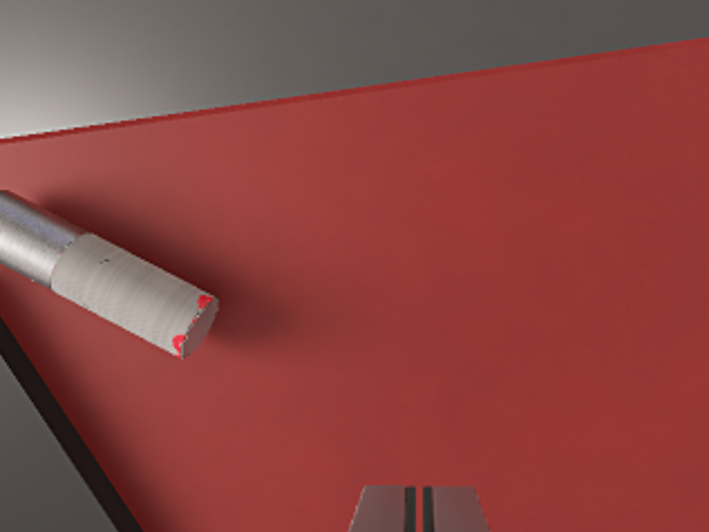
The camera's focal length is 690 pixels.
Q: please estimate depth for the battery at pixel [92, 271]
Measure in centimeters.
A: 18.3
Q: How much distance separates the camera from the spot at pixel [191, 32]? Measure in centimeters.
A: 113.9
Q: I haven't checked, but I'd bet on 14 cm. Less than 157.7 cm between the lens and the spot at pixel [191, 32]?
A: Yes.
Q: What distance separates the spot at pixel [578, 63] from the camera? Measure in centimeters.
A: 17.1
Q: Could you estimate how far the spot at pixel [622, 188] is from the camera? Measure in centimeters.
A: 17.2
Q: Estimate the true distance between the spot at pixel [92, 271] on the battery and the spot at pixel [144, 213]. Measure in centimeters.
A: 2.3
